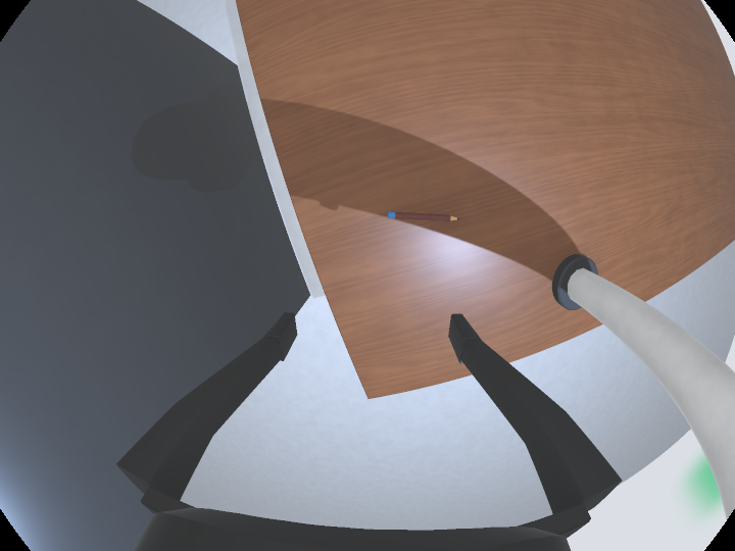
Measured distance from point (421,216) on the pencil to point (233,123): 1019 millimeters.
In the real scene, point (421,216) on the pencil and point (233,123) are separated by 1019 millimeters, point to point.
